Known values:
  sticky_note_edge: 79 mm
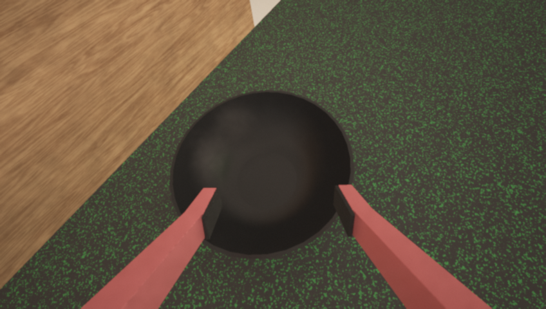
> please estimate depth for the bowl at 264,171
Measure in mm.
approx. 265 mm
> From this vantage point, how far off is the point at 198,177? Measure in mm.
approx. 240 mm
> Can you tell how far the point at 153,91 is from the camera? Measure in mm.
approx. 634 mm
